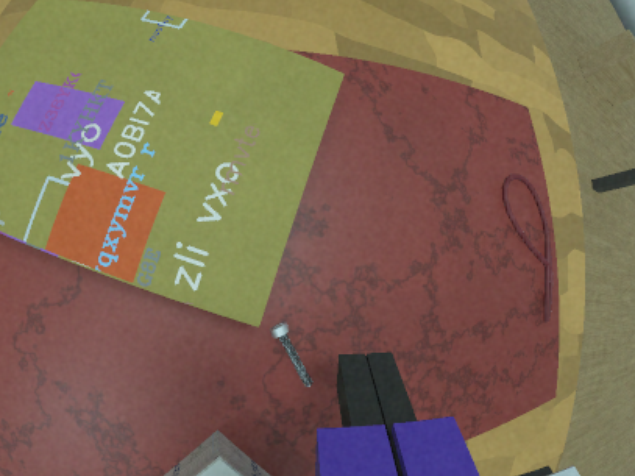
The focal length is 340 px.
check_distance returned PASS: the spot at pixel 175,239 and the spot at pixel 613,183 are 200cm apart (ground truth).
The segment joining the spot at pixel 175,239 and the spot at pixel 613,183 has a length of 200cm.
